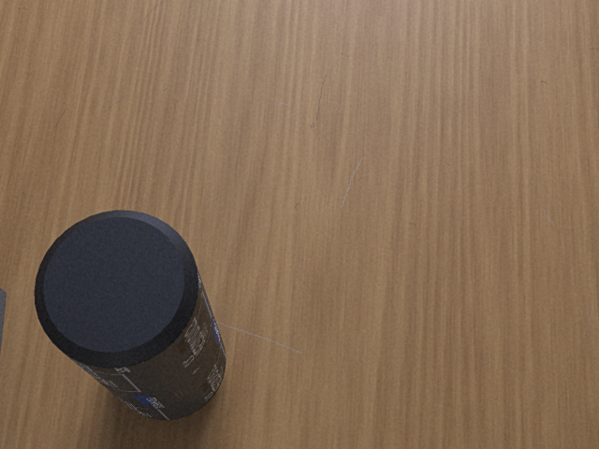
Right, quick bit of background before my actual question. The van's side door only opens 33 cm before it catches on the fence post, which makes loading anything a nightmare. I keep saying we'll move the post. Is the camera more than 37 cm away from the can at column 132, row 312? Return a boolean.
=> False
